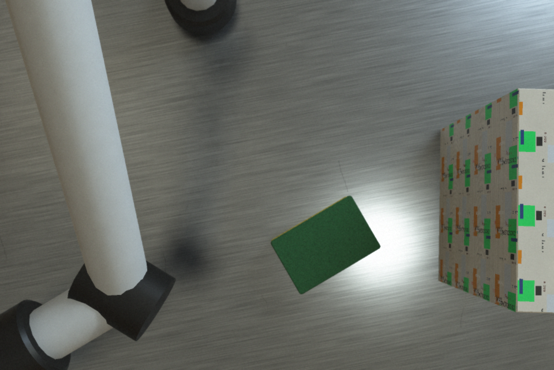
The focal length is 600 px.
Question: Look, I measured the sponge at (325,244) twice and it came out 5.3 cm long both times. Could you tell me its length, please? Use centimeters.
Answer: 5.3 cm

